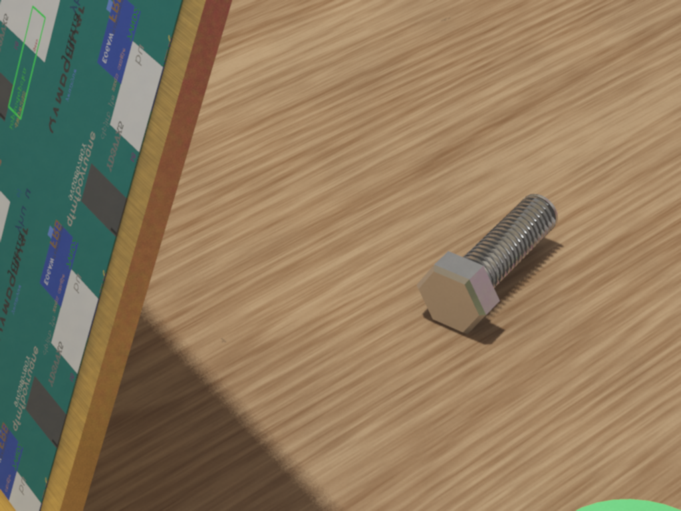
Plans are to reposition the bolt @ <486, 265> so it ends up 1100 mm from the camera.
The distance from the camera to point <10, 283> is 498 mm.
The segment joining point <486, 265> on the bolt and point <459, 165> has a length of 88 mm.
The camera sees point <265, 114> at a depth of 702 mm.
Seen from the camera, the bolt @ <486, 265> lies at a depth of 593 mm.
